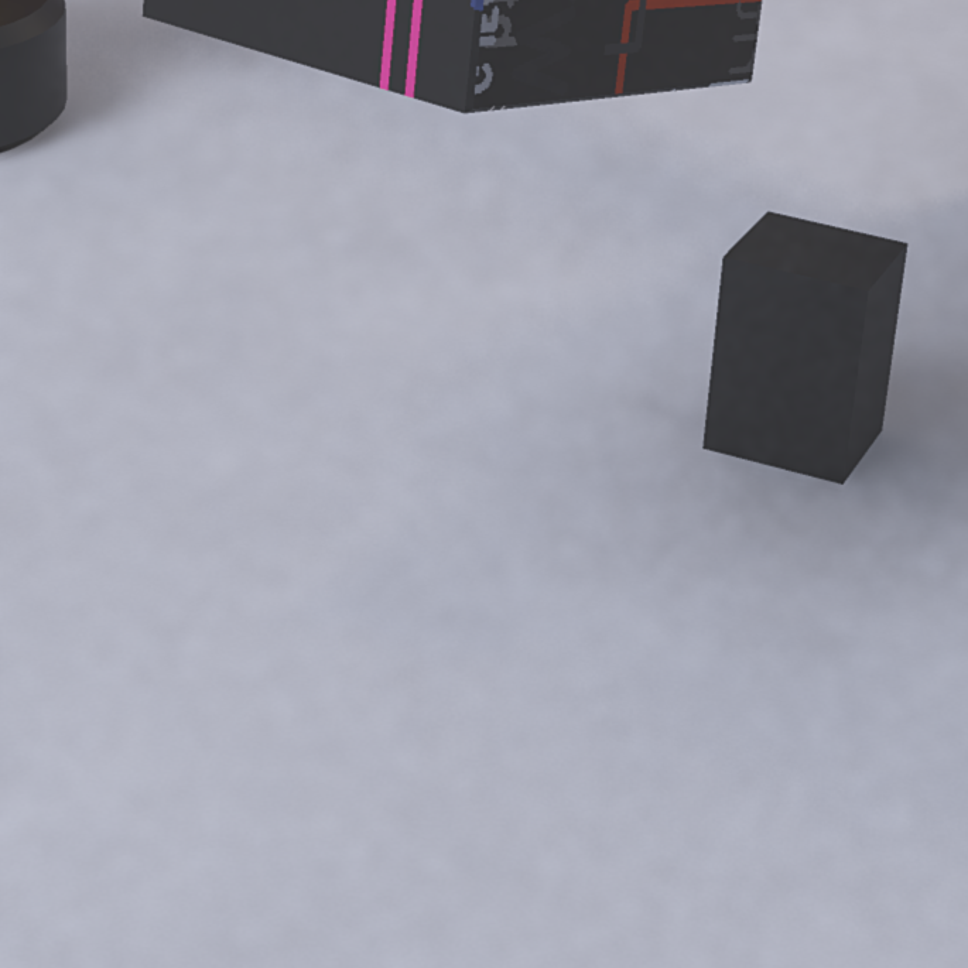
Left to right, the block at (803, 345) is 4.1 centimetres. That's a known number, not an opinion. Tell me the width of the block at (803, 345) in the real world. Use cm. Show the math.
True span ≈ 4.1 cm (from the question)
So the width is 4.1 cm.
